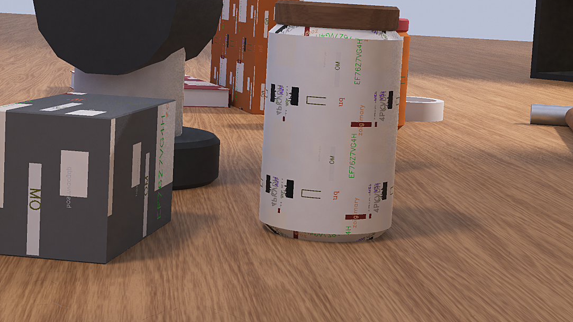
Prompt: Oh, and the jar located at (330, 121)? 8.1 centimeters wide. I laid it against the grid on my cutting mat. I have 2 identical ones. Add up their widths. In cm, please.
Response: 16.2

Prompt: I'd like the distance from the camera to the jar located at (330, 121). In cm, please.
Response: 67.4

